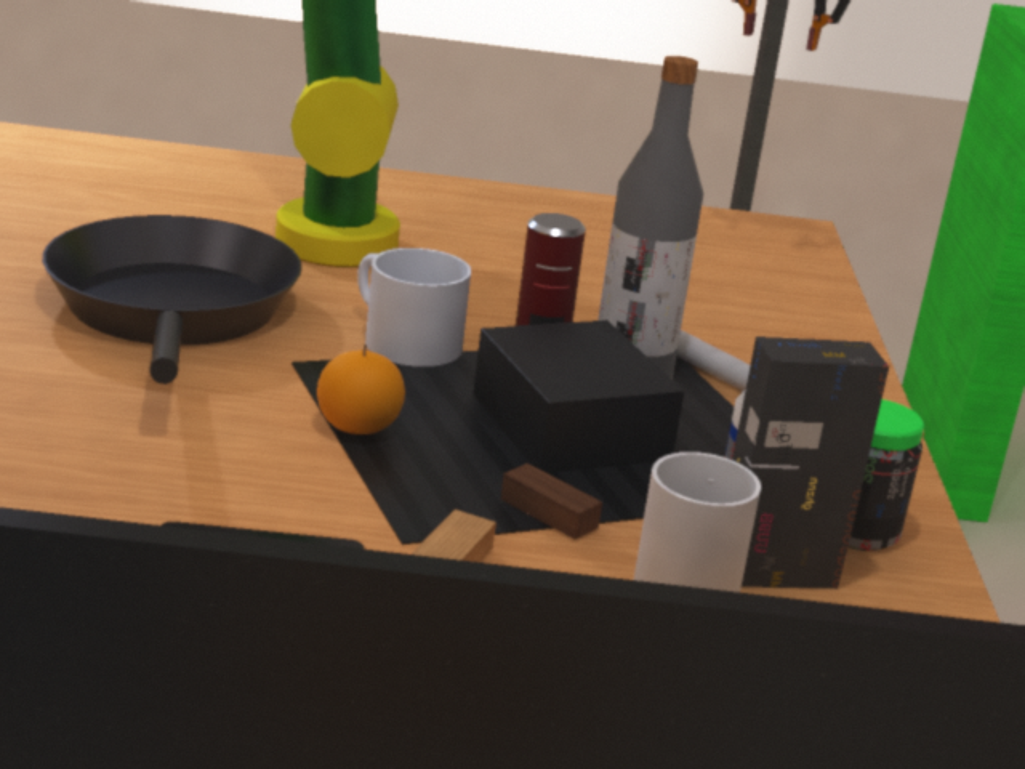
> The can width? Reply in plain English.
0.052 metres wide.
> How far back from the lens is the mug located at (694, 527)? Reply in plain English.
Depth: 1.11 metres.
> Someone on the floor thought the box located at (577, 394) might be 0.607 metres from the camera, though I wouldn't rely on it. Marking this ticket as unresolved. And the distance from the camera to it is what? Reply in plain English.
I'd estimate 1.339 metres.
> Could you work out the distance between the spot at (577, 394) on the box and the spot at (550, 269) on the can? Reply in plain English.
Estimated: 0.195 metres.
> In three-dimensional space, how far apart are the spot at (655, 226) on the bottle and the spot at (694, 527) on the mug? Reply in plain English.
Somewhere around 0.399 metres.
